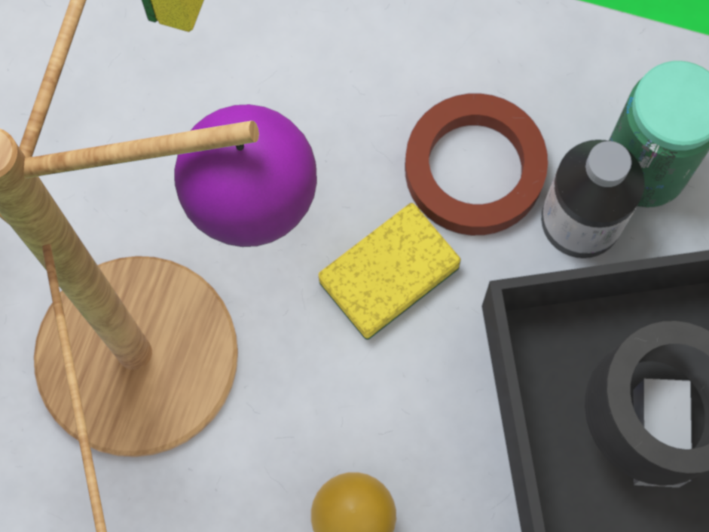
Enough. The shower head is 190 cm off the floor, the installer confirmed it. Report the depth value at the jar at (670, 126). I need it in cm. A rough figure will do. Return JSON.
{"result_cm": 99}
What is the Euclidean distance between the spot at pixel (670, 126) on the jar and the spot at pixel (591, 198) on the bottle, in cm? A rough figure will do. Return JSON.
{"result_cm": 8}
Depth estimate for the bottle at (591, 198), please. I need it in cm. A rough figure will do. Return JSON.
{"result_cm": 100}
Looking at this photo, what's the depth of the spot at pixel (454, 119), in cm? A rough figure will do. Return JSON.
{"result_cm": 111}
